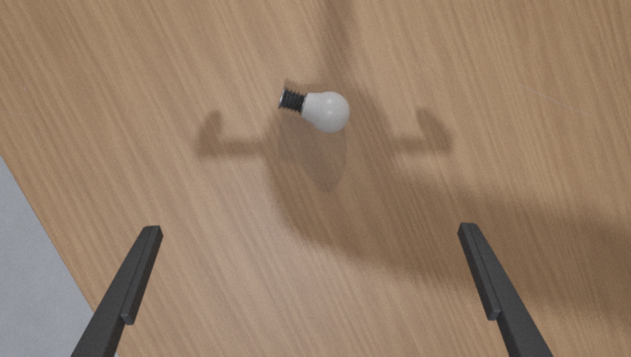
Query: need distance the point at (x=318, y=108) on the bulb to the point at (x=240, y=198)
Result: I'd say 0.065m.
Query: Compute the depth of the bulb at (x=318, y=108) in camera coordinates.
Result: Roughly 0.197m from the viewpoint.
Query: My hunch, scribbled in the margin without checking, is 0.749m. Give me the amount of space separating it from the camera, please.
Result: The depth is 0.197m.
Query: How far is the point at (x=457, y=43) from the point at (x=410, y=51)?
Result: Approximately 0.025m.
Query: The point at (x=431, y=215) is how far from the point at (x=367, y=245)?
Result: ~0.039m
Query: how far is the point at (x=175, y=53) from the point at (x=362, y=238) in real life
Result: It's about 0.138m.
